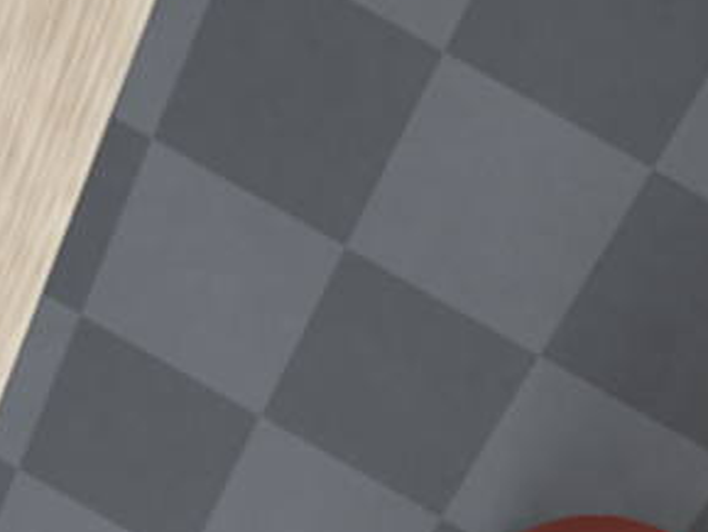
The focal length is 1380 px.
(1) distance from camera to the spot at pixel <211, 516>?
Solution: I'd say 399 mm.
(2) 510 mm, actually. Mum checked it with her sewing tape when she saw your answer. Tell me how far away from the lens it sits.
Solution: It's 510 mm, as stated.
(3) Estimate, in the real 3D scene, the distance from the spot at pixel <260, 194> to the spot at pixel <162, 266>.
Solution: It comes to 46 mm.
